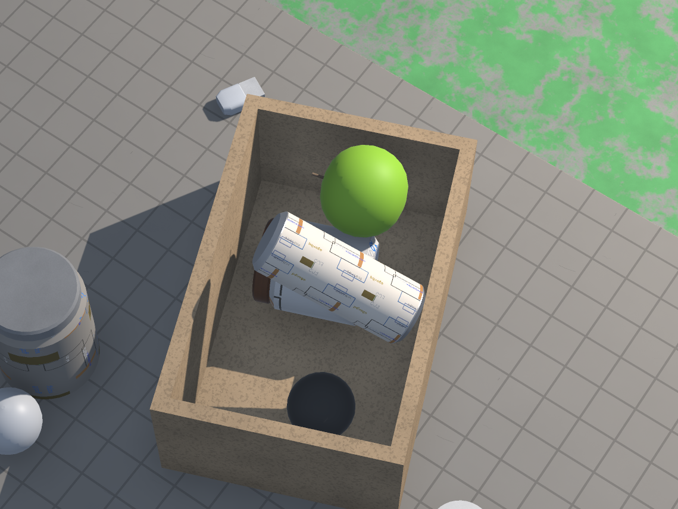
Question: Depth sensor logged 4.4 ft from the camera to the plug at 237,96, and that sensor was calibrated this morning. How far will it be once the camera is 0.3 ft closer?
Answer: 4.1 ft

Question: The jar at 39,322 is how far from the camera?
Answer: 3.8 ft

